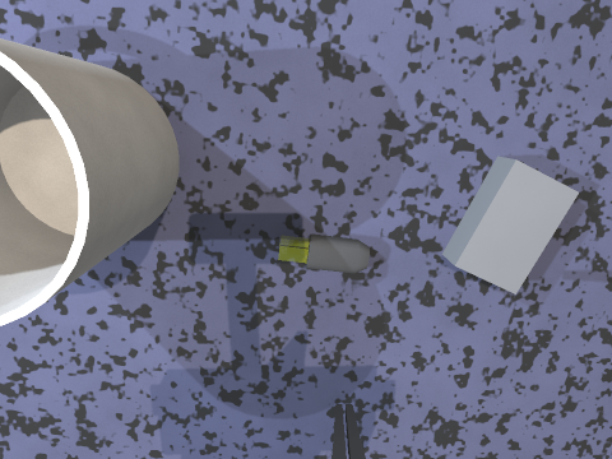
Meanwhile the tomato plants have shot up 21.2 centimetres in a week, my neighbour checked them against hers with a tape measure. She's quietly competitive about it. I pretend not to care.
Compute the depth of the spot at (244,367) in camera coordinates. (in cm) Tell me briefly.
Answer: That's 25.3 centimetres.
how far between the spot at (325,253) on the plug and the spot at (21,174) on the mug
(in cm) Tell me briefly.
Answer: It comes to 15.6 centimetres.
